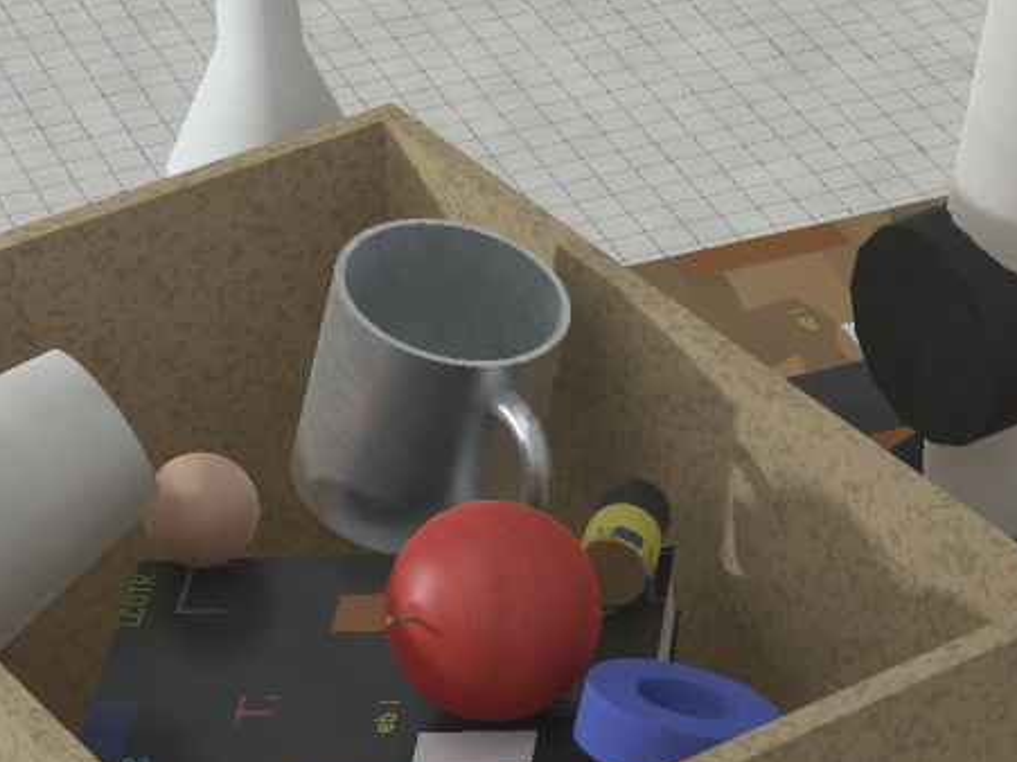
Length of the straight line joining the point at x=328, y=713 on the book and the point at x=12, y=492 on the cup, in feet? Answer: 0.4 ft
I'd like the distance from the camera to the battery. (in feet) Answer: 4.5 ft
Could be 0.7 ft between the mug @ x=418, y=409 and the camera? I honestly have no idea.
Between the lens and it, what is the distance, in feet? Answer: 4.6 ft
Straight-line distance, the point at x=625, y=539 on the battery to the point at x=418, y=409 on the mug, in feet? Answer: 0.3 ft
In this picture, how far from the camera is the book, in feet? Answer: 4.4 ft
